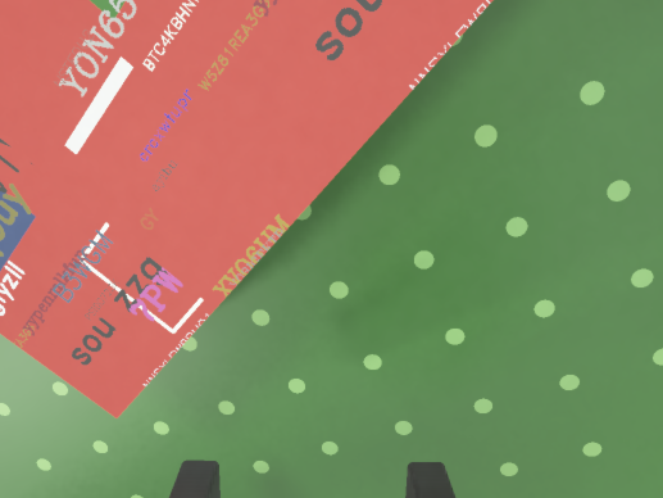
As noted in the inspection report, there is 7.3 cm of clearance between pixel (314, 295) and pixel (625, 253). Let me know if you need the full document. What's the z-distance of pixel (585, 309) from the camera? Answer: About 13.4 cm.
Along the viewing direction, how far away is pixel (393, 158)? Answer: About 12.7 cm.
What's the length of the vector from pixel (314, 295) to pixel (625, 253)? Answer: 7.3 cm.
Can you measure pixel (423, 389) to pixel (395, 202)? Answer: About 5.2 cm.
